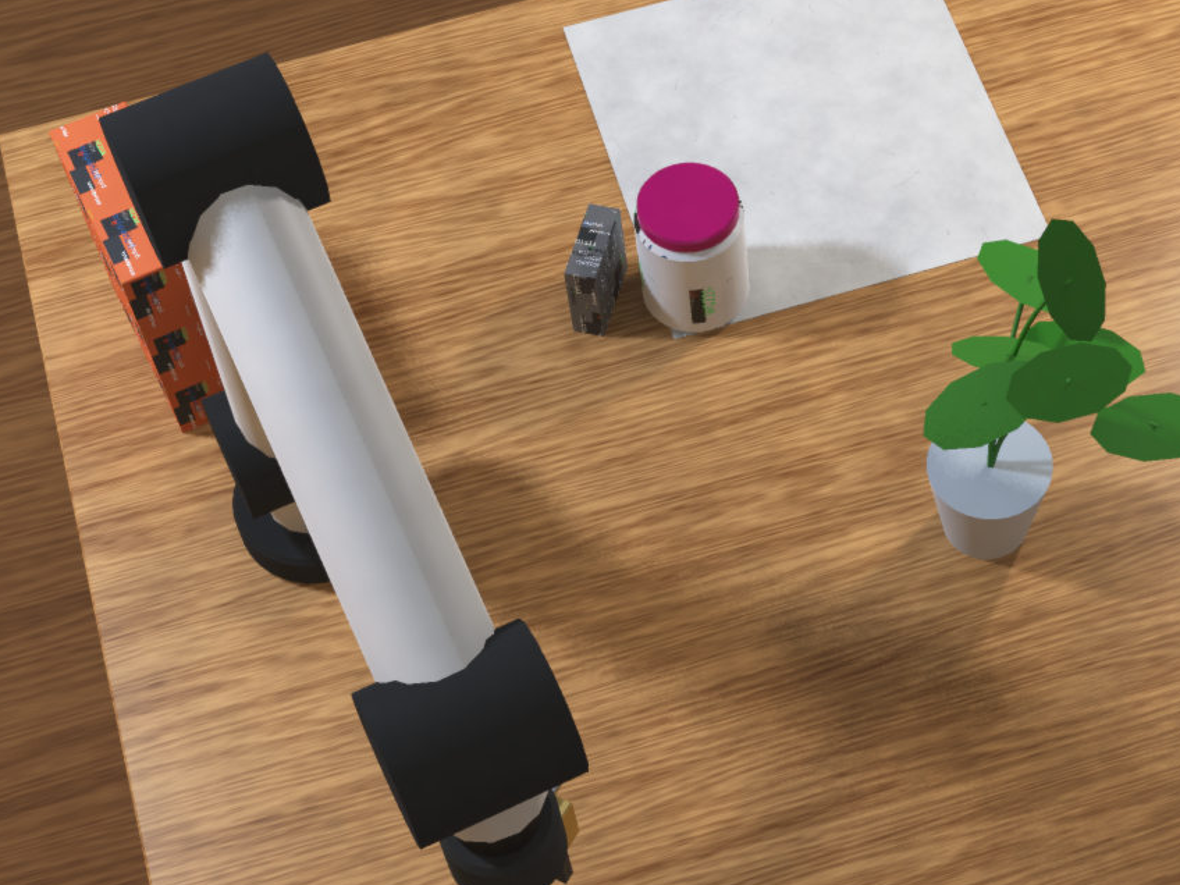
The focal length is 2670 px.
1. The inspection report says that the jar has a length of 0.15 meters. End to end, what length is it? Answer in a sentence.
It's 0.15 meters long.
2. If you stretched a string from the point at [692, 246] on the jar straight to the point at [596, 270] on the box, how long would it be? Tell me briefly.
0.09 meters
